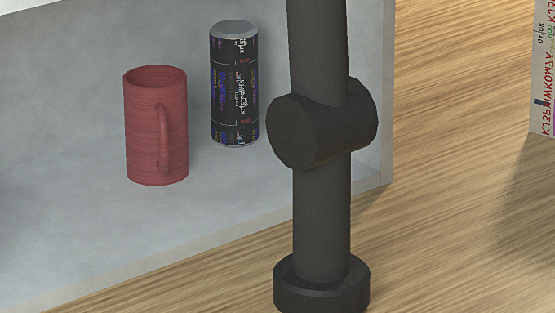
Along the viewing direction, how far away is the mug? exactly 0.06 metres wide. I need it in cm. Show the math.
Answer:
Physical size = 6.0 cm, as given
Opposite edges: (125, 126), (187, 124)
Size in pixels = sqrt((187 - 125)^2 + (126 - 124)^2) = 62 px
Focal length: about 1660 px
Distance = focal length * physical size / size in pixels = 1660 * 6.0 / 62 = 160.6 cm
